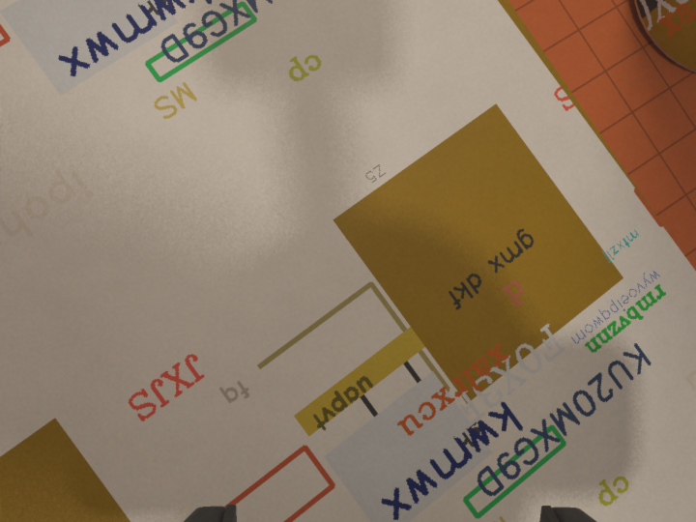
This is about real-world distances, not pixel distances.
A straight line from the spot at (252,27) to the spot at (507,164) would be 8.3 centimeters long.
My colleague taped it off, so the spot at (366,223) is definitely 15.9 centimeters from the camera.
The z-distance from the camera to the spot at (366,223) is 15.9 centimeters.
